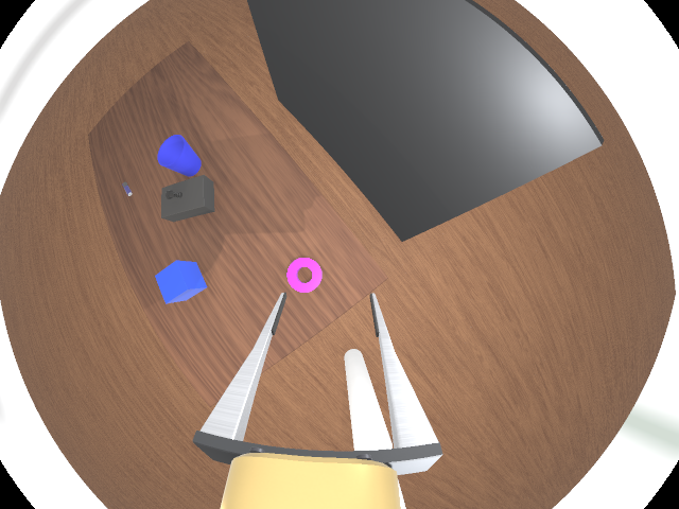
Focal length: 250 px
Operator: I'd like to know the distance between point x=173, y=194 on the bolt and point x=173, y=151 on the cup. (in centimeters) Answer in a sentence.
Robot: The 3D distance between point x=173, y=194 on the bolt and point x=173, y=151 on the cup comes to 11.7 cm.
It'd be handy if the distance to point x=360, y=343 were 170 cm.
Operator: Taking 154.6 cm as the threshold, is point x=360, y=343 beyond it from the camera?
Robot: No.
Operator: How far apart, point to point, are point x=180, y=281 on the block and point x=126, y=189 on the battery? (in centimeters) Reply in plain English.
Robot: Straight-line distance, point x=180, y=281 on the block to point x=126, y=189 on the battery: 36.9 cm.
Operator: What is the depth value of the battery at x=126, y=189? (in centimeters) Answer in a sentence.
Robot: The camera sees the battery at x=126, y=189 at a depth of 48.2 cm.
